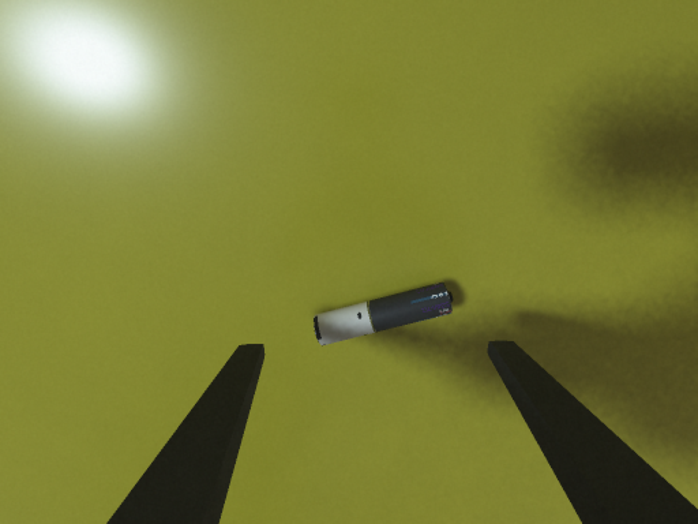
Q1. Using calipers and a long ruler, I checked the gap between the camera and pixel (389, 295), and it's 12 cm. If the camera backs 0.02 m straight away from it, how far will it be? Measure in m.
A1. That comes to 0.14 m.

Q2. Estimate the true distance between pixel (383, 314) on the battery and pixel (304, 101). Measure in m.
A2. 0.065 m

